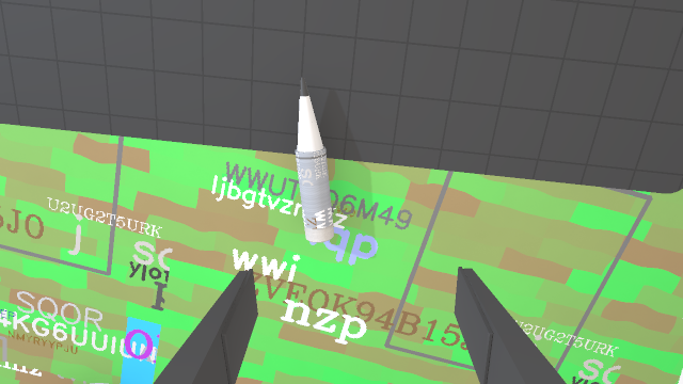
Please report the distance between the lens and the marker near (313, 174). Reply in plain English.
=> It's 0.236 meters away.
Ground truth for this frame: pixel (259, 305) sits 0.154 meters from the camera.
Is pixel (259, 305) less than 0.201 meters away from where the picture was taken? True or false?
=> True
